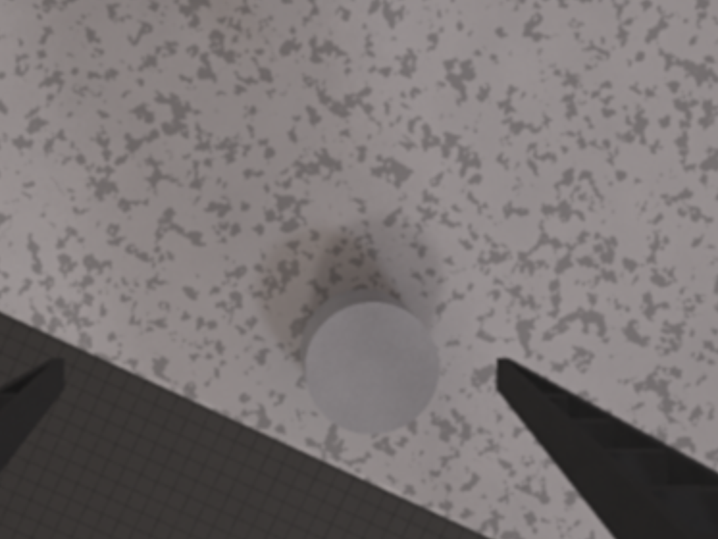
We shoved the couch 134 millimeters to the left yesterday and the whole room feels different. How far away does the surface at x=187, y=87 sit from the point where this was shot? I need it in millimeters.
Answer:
approx. 225 millimeters
